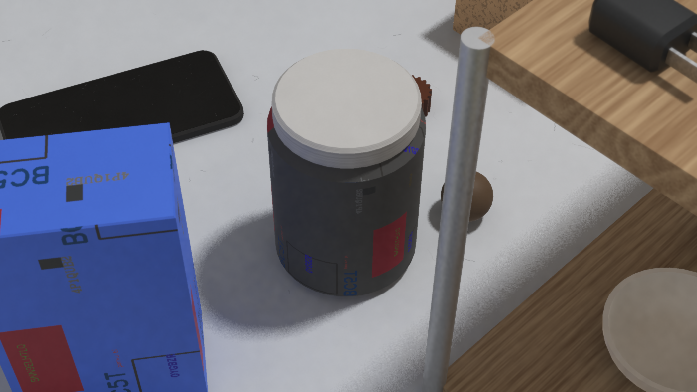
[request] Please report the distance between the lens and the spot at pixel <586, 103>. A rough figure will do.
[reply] The spot at pixel <586, 103> sits about 38cm away.
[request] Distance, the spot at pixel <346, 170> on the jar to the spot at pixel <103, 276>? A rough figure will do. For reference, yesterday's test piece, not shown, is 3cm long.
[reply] They're about 13cm apart.
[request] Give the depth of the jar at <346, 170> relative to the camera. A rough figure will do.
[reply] The camera is 55cm from the jar at <346, 170>.
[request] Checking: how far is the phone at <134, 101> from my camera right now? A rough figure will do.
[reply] 73cm, roughly.
